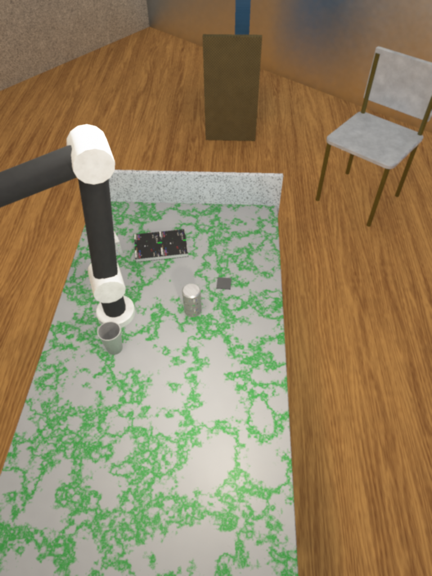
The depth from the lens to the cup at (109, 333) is 1586 mm.
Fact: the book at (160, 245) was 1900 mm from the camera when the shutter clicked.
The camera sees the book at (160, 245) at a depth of 1900 mm.
